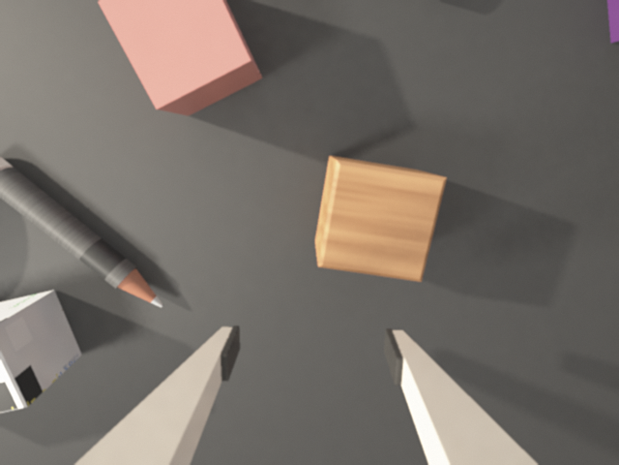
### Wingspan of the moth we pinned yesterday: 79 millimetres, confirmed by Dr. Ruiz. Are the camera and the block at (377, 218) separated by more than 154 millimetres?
No

